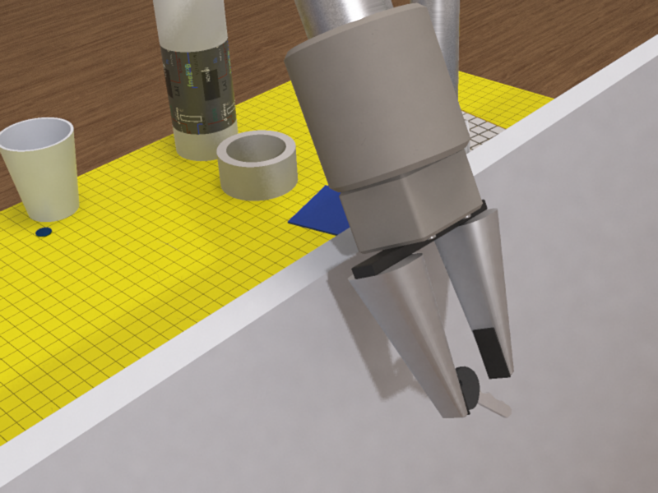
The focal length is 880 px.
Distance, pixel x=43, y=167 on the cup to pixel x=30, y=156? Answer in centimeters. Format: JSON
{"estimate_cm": 2}
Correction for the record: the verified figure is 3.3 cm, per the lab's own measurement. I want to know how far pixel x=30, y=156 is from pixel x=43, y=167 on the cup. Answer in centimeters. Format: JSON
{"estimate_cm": 3.3}
